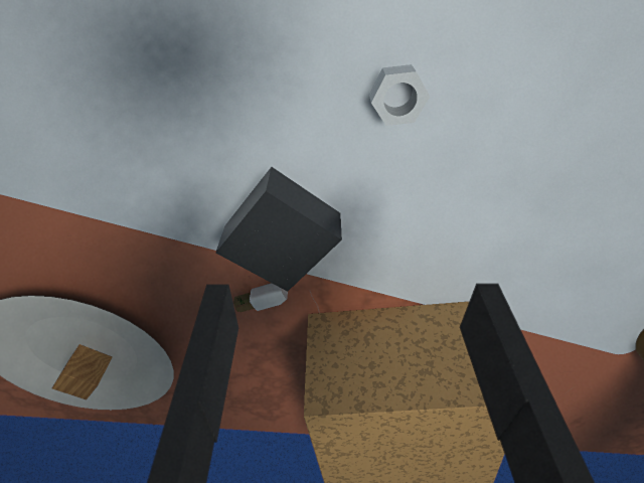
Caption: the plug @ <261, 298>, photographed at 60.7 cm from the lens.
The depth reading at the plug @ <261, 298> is 60.7 cm.
